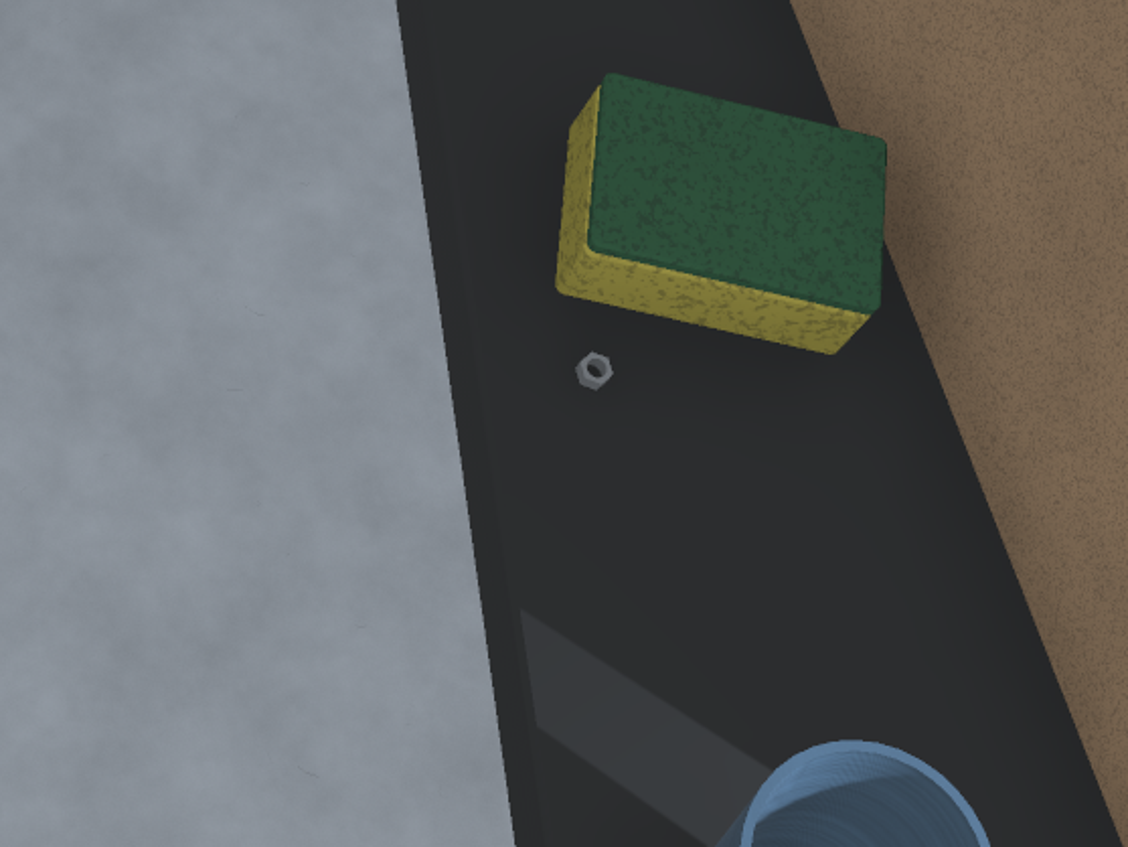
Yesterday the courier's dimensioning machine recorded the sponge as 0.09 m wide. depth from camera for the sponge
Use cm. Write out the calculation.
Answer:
True span ≈ 9.0 cm (given)
Endpoints: (700, 323), (750, 105)
Span in the image = √((750 - 700)² + (323 - 105)²) = 224 px
Focal length ≈ 3350 px
Distance = focal length · true span / span in the image = 3350 · 9.0 / 224 = 134.6 cm
